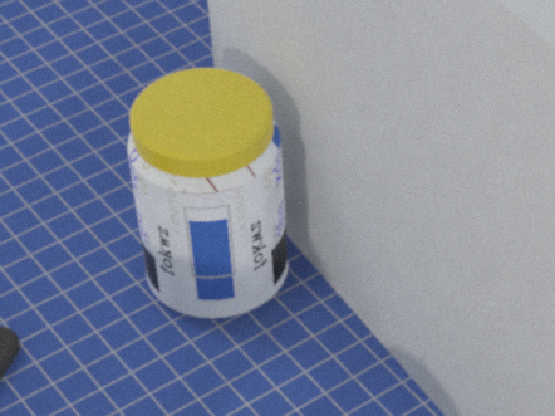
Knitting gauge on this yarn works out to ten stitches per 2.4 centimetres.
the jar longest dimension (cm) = 13
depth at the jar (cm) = 77
